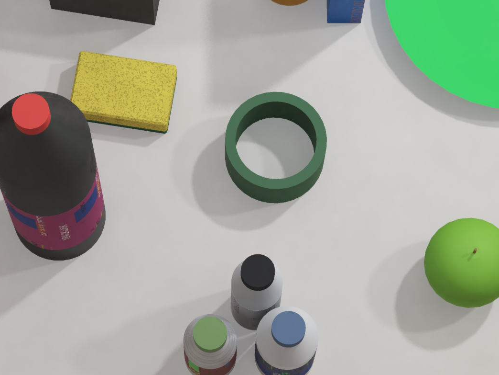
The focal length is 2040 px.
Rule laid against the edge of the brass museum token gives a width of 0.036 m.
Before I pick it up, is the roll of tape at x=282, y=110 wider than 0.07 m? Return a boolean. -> true
